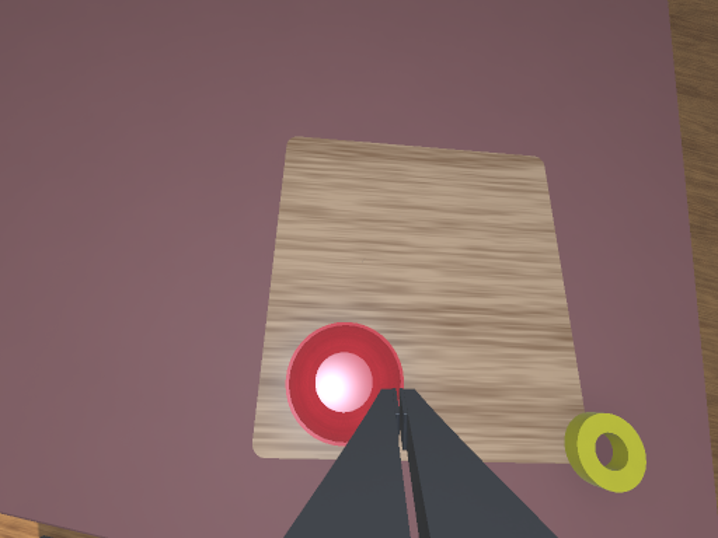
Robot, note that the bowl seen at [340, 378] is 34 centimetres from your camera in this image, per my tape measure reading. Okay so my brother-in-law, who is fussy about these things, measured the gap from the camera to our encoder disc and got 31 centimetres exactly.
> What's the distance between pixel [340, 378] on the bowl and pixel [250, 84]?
Approx. 37 centimetres.
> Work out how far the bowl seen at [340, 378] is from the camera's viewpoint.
34 centimetres.
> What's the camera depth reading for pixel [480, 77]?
Approx. 49 centimetres.
